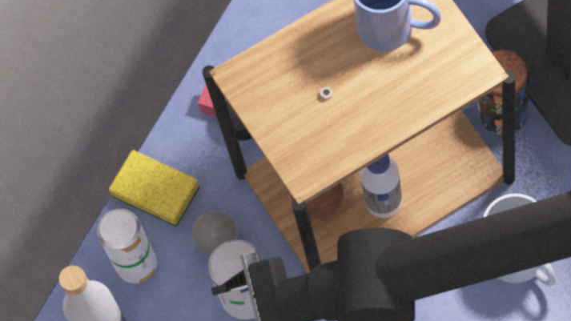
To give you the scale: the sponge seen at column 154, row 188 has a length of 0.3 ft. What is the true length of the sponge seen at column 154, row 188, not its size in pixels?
0.3 ft

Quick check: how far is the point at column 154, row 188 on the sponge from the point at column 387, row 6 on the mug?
1.3 ft

